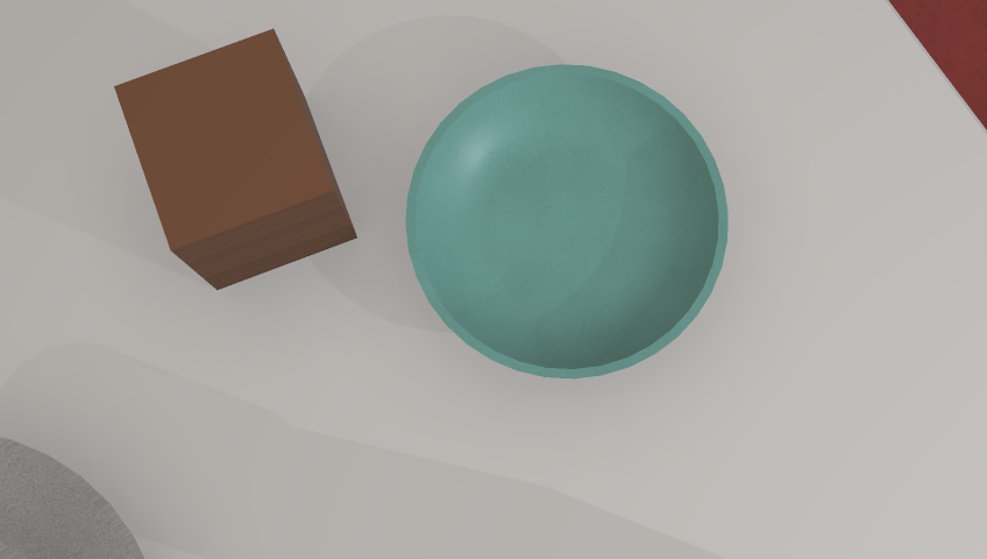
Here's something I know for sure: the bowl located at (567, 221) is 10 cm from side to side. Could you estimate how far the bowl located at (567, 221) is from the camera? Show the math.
Physical span = 10.0 cm (given)
Edge pixels: (454, 108), (679, 333)
Apparent span = sqrt((679 - 454)^2 + (333 - 108)^2) = 318 px
Focal length: about 1340 px
Depth = focal length * physical span / apparent span = 1340 * 10.0 / 318 = 42.1 cm
